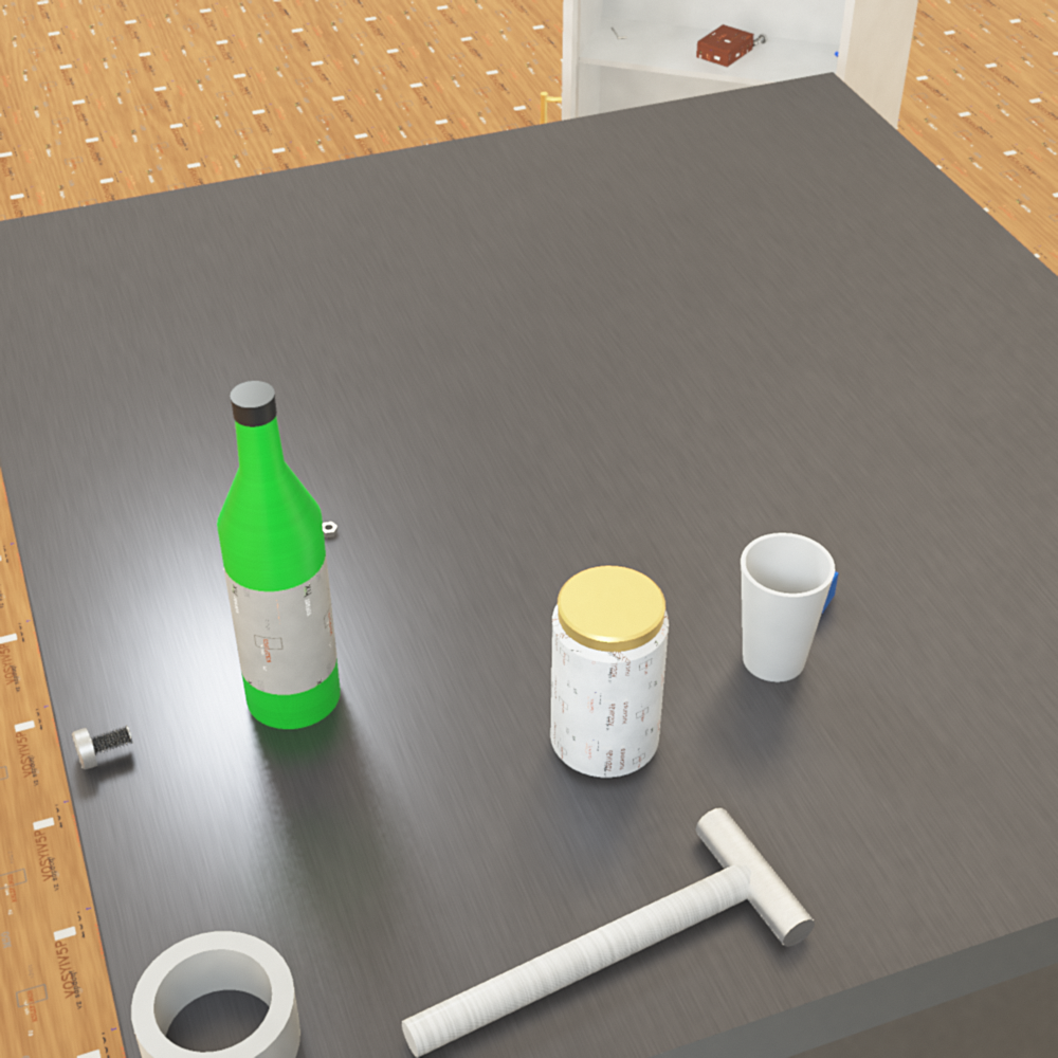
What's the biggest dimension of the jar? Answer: 16.4 cm
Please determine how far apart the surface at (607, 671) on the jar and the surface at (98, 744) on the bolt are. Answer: 39.9 cm
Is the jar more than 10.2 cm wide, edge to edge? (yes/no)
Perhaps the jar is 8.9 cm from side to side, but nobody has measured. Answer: no
